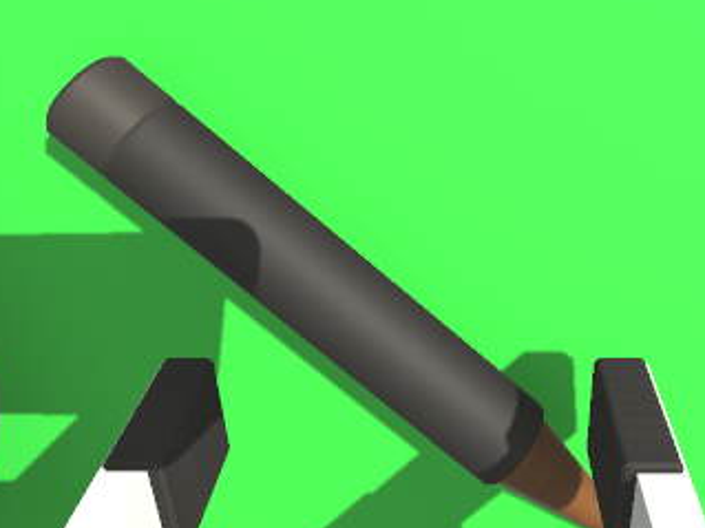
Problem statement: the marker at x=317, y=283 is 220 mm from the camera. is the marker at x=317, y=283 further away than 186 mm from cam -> Yes.
